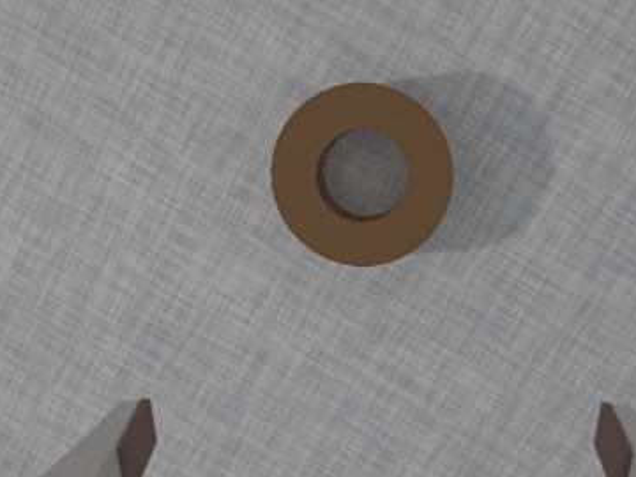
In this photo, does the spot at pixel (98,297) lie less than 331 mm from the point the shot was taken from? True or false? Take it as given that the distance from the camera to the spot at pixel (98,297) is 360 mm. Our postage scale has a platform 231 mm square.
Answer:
false
